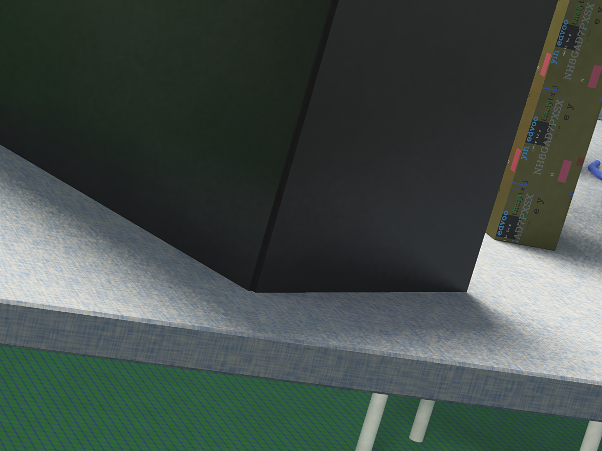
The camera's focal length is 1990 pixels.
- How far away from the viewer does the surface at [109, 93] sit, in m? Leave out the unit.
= 1.34
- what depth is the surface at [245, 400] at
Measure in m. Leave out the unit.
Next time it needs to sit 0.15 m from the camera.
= 3.88
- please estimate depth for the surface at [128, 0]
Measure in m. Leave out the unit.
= 1.33
